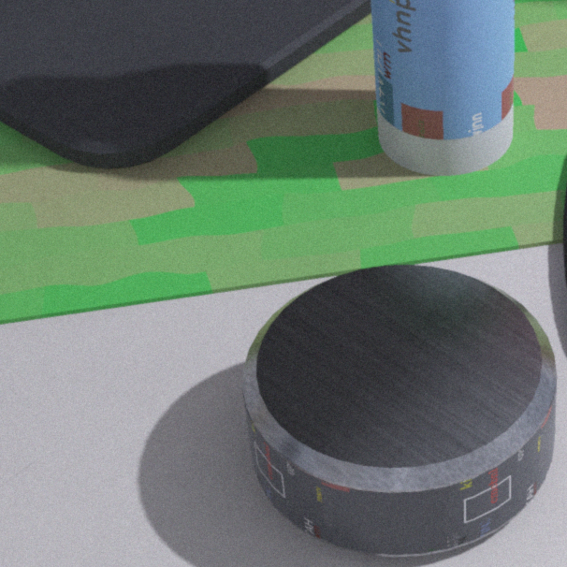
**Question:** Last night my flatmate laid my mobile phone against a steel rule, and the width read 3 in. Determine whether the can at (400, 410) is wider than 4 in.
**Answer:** no

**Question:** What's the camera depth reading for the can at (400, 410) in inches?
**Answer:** Roughly 19 in from the viewpoint.

